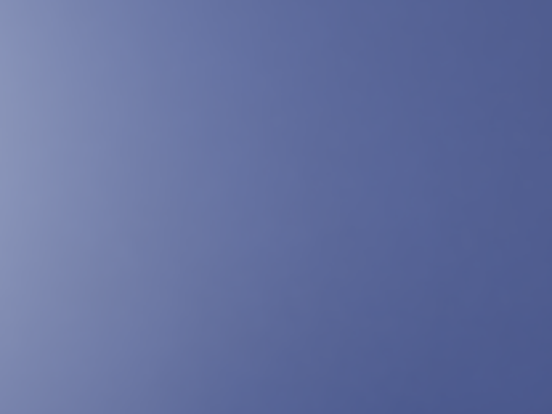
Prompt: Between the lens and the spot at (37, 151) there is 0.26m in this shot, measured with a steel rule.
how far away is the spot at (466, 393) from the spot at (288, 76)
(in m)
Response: 0.087m

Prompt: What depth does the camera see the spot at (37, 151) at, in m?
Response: 0.26m

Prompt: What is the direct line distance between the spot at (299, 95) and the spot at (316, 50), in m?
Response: 0.012m

